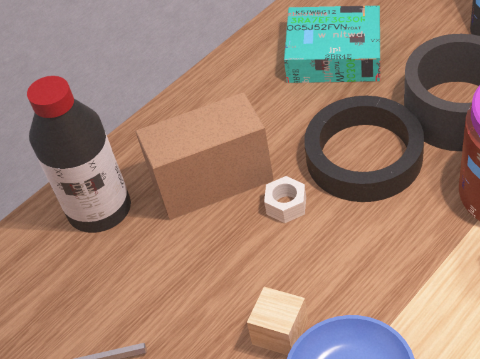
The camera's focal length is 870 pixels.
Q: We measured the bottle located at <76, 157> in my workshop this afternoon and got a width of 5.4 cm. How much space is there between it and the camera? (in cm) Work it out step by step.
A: Real span ~ 5.4 cm (given)
Edge pixels: (43, 168), (107, 138)
Apparent span = sqrt((107 - 43)**2 + (168 - 138)**2) = 71 px
Depth = focal length * real span / apparent span = 870 * 5.4 / 71 = 66.2 cm
